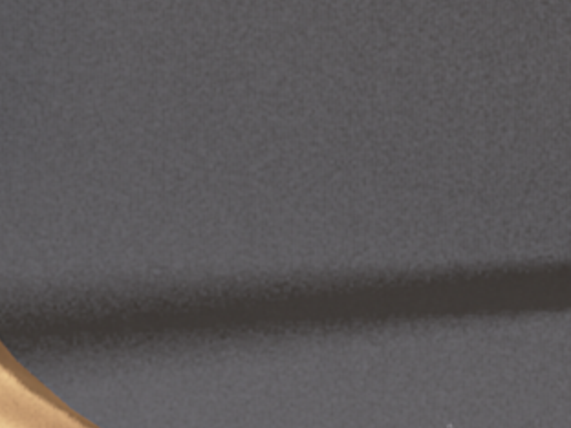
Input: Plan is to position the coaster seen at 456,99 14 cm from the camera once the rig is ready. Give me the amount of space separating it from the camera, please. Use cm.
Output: 11.6 cm
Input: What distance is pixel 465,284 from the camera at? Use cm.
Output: 13 cm
